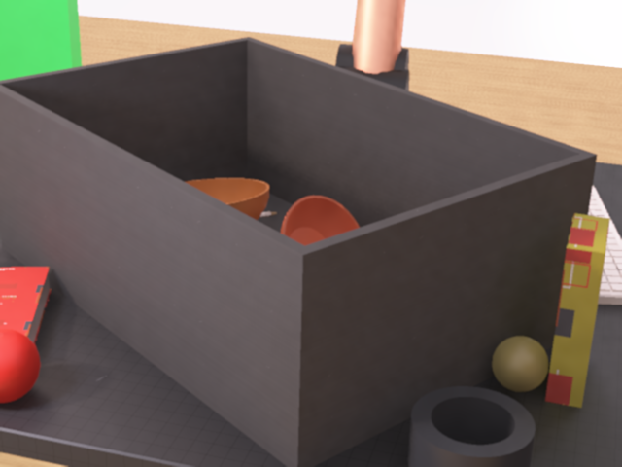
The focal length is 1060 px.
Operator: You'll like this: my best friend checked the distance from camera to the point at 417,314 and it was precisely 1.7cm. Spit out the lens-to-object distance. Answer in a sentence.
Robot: That 1.7cm doesn't fit this picture. I'd estimate 99.5cm.
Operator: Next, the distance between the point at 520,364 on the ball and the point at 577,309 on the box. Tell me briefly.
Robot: About 8.2cm apart.
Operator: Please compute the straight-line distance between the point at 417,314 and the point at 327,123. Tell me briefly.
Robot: Around 47.9cm, point to point.
